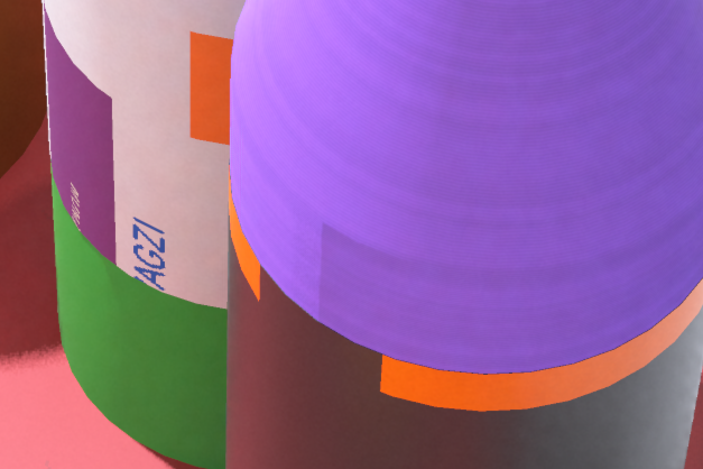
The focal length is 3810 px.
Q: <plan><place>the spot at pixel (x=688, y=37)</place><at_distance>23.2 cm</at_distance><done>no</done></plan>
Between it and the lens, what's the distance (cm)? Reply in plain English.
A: The spot at pixel (x=688, y=37) sits about 41.9 cm away.
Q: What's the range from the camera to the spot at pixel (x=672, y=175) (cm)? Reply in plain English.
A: It's 42.2 cm away.
